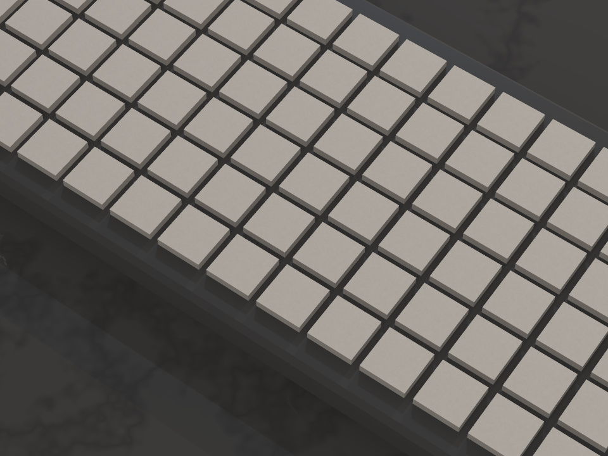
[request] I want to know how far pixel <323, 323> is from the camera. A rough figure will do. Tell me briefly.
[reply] The depth is 51 cm.
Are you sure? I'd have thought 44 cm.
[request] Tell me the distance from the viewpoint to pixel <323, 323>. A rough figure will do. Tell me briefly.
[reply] It's 51 cm away.
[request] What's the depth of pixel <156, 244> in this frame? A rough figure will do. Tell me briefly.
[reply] Roughly 53 cm.
